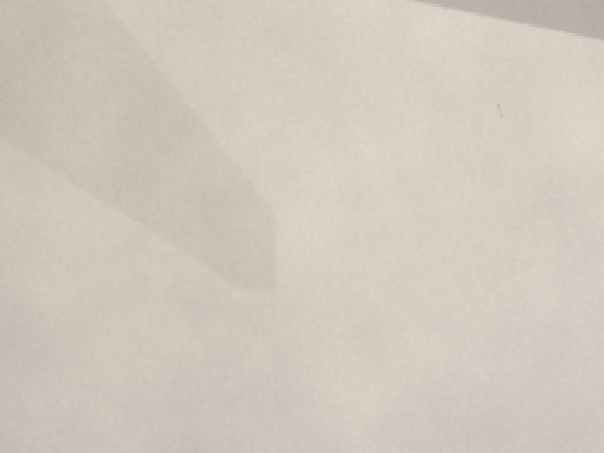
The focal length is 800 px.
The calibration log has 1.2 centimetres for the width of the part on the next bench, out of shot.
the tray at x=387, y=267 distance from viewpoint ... 14.8 centimetres.
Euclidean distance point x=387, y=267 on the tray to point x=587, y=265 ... 3.7 centimetres.
